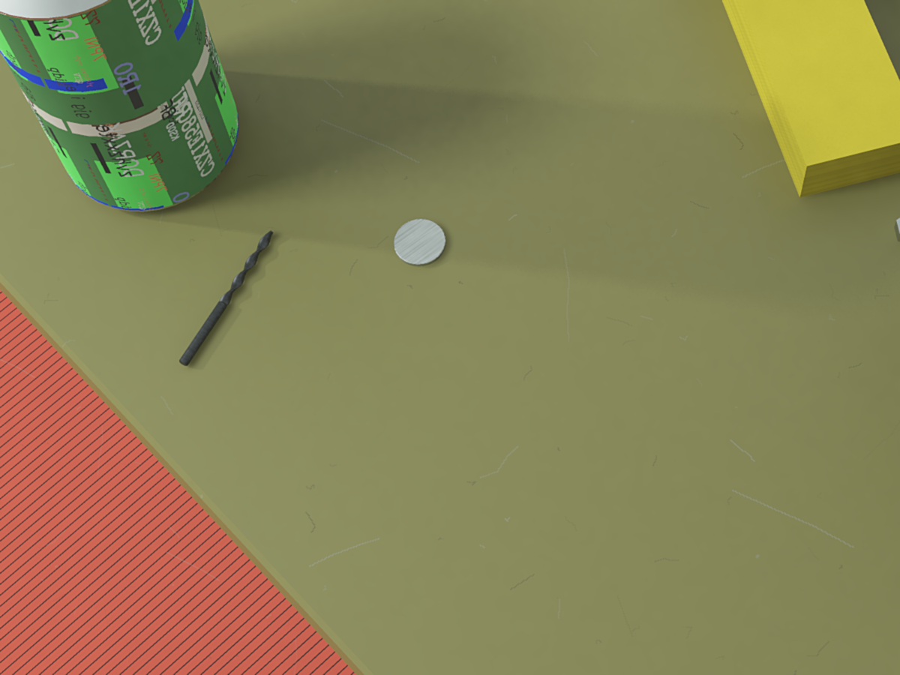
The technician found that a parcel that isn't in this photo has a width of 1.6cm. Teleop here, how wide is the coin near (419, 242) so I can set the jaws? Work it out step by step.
Depth ≈ 57.0 cm
Edge pixels: (394, 242), (445, 242)
Span in pixels = 445 − 394 = 51 px
Focal length ≈ 1620 px
Physical span = depth × span in pixels ÷ focal length = 57.0 × 51 ÷ 1620 = 1.8 cm
